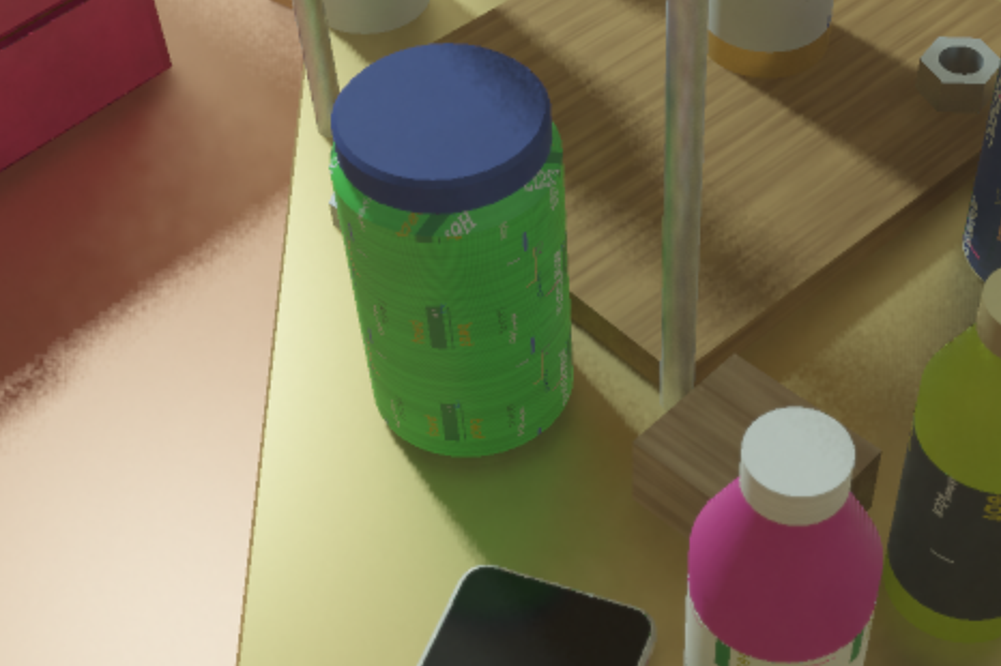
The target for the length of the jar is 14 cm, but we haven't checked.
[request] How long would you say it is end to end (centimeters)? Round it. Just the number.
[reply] 15
